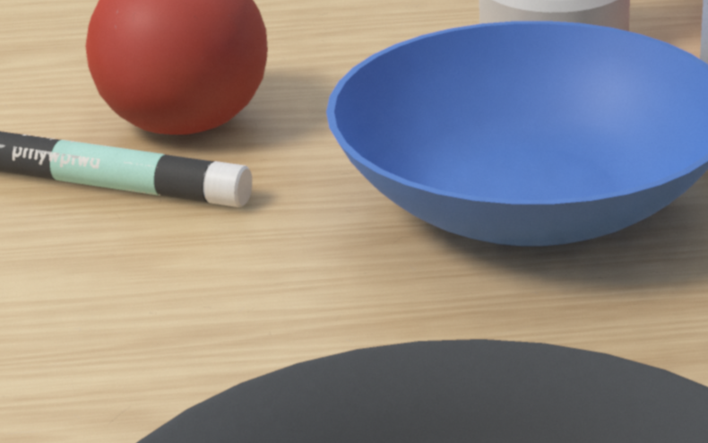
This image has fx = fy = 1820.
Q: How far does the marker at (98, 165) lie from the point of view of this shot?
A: 73.3cm
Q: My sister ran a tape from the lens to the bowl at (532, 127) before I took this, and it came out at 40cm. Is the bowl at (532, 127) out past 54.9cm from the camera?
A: no
